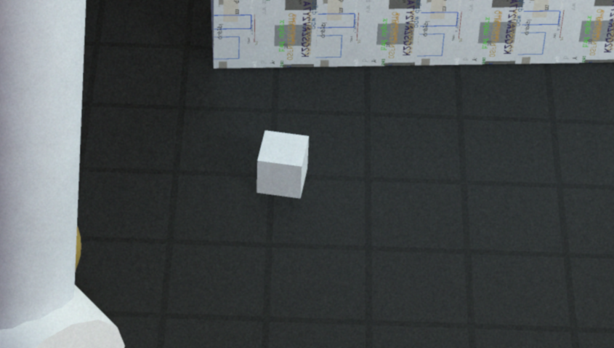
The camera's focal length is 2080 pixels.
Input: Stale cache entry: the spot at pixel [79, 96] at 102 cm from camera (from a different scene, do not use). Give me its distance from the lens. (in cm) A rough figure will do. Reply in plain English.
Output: It's roughly 81 cm from the lens.
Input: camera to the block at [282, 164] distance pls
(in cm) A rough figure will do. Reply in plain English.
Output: I'd estimate 111 cm.
